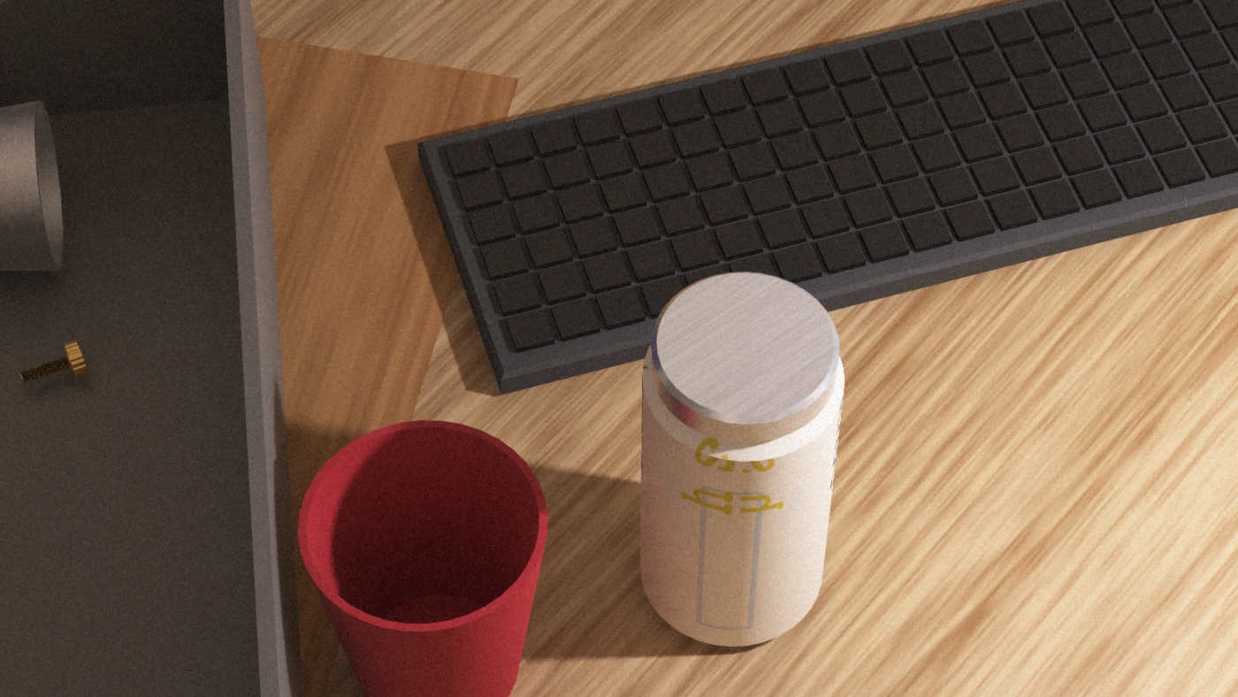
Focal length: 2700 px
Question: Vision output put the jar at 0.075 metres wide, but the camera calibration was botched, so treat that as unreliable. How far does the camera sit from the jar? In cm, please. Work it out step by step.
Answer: Real size ≈ 6.8 cm
Endpoints: (641, 457), (834, 460)
Apparent size = √((834 − 641)² + (460 − 457)²) = 193 px
Distance = focal length × real size / apparent size = 2700 × 6.8 / 193 = 95.1 cm
